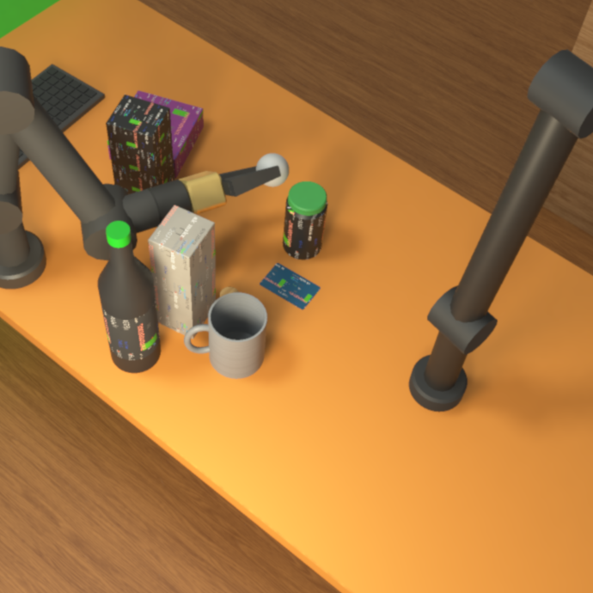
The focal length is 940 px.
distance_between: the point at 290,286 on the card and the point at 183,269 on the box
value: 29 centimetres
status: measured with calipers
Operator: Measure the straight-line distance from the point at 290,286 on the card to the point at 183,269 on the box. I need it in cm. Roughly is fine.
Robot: 29
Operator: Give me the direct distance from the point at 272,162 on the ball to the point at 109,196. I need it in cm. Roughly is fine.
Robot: 29
